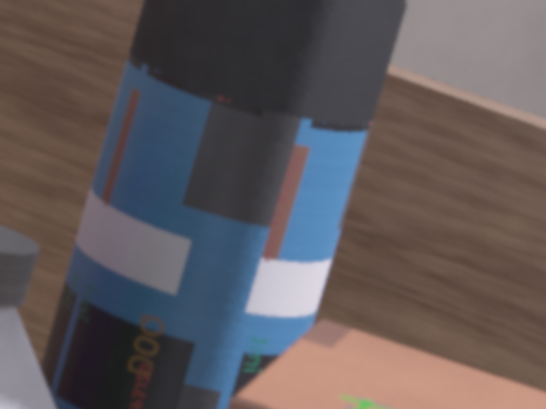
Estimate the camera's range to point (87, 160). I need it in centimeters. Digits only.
140.1

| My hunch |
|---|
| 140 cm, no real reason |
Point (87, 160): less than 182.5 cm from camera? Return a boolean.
True

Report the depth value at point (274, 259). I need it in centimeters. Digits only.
114.1

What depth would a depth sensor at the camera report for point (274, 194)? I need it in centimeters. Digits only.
113.4

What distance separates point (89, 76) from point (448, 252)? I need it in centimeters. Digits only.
15

